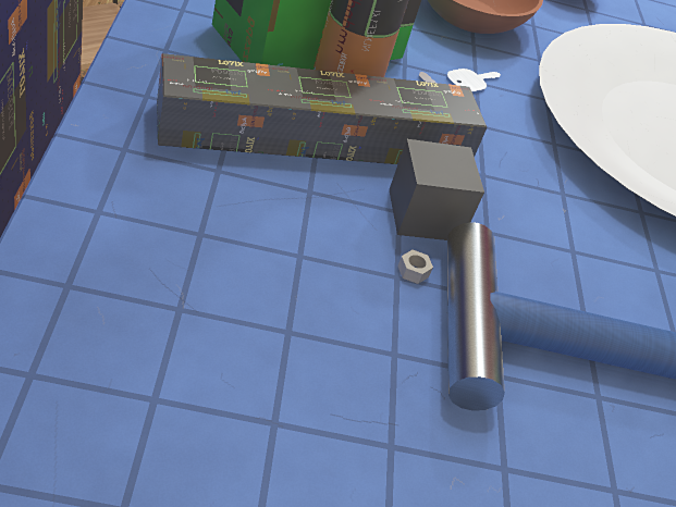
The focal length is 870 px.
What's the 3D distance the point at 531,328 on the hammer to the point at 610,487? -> 3.4 inches
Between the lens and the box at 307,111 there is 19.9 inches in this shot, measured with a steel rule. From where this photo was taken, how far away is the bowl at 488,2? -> 28.4 inches
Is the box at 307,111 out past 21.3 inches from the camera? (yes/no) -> No
